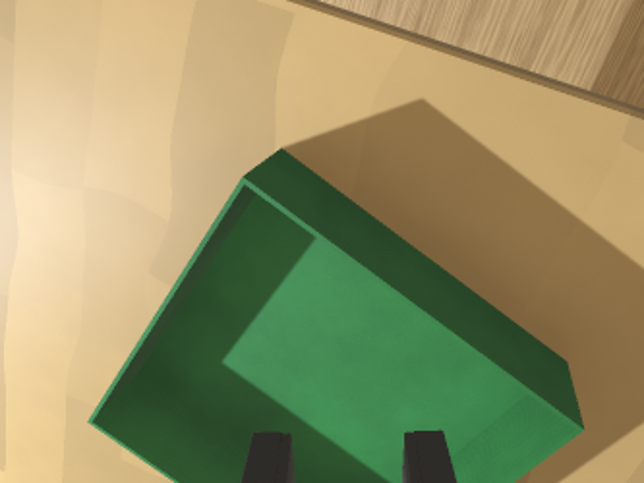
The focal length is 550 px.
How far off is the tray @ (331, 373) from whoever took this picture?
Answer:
About 30.5 cm.
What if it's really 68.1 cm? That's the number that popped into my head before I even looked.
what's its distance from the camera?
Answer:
About 30.5 cm.
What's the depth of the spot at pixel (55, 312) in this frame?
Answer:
About 34.4 cm.
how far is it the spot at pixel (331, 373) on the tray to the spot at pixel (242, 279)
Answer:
About 7.2 cm.
